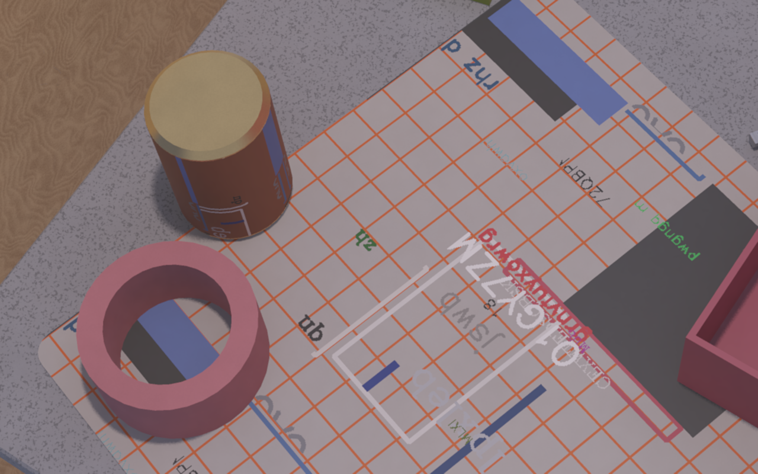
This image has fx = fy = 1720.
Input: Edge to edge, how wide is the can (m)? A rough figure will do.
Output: 0.07 m
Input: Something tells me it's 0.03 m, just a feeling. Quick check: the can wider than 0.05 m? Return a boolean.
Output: true
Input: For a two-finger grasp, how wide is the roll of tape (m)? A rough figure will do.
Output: 0.1 m
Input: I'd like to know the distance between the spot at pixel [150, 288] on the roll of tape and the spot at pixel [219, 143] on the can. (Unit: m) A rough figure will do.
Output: 0.11 m
